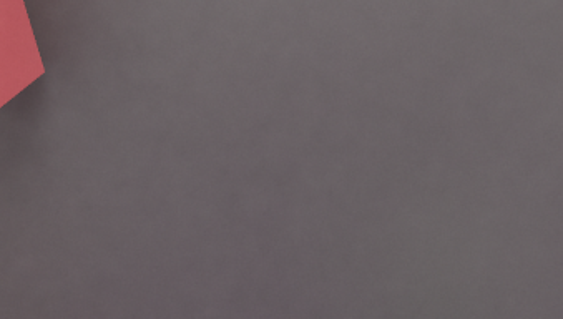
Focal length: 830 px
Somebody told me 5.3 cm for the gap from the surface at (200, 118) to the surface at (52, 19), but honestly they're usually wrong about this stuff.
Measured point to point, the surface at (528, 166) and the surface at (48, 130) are 17.8 cm apart.
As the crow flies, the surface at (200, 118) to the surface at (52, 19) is 6.3 cm.
